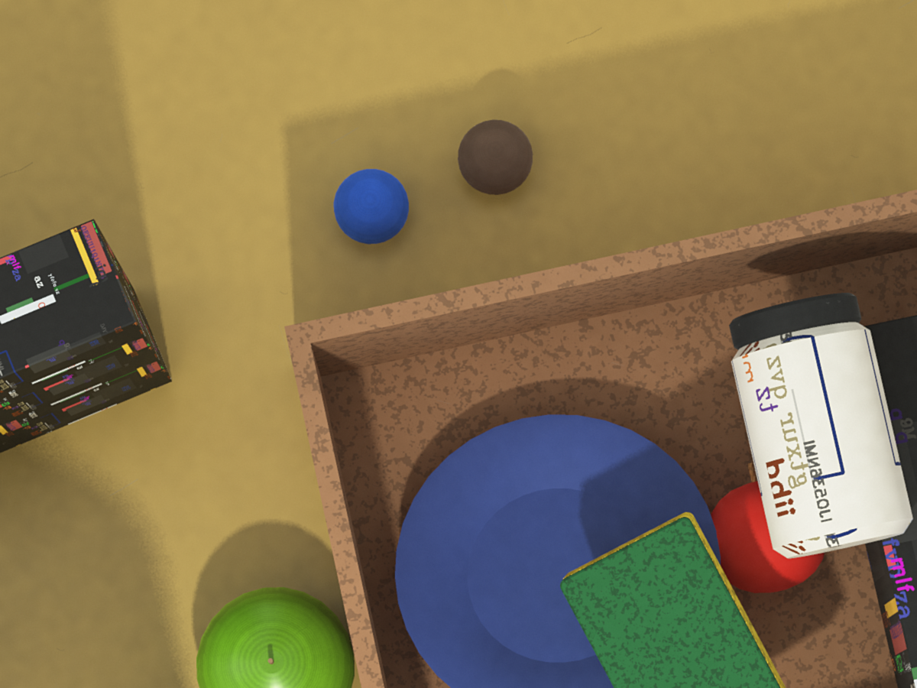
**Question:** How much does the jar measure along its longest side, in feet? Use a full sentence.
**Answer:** The span of the jar along its longest direction is 0.4 feet.

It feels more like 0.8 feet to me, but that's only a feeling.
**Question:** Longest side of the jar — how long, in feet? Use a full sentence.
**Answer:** The overall length of the jar works out to 0.4 feet.

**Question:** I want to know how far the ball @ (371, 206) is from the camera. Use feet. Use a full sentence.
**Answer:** The ball @ (371, 206) has a depth from the camera of 6.1 feet.

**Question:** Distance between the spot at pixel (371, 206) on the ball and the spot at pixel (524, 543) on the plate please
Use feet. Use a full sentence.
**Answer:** From the spot at pixel (371, 206) on the ball to the spot at pixel (524, 543) on the plate it is 0.6 feet.

